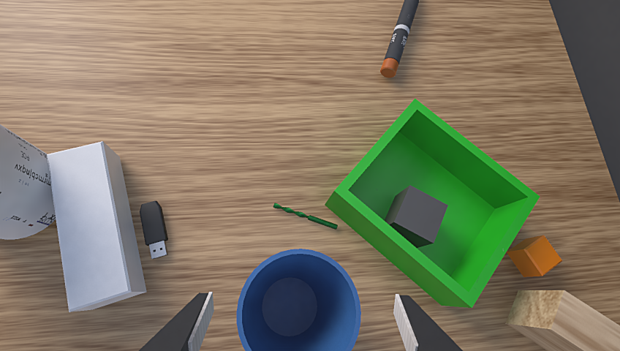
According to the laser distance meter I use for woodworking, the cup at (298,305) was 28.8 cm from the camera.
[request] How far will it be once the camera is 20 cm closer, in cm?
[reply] 8.8 cm.
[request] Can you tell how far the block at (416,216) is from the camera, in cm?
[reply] Around 28.8 cm.
